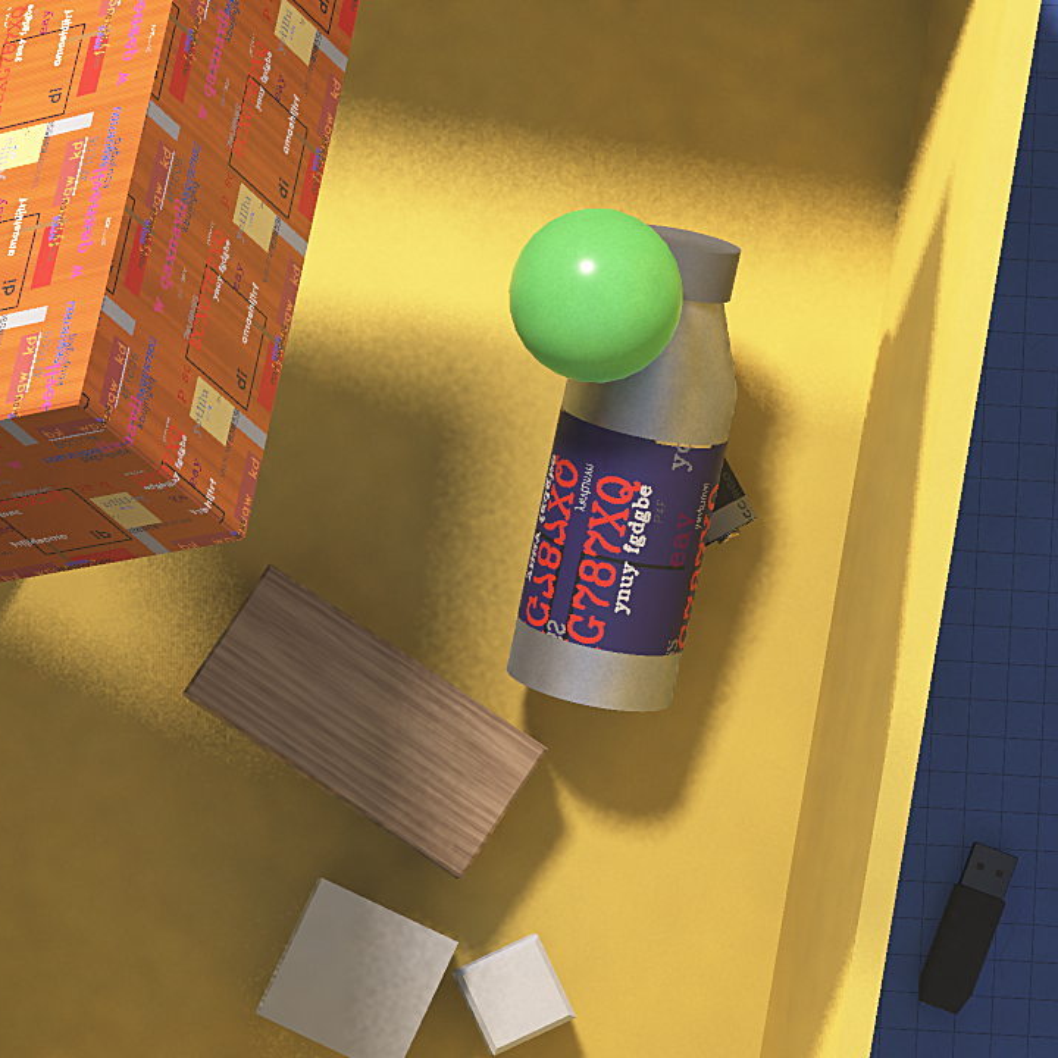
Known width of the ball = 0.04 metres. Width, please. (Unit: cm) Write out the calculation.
Actual size ≈ 4.0 cm (from the question)
So the width is 4.0 cm.
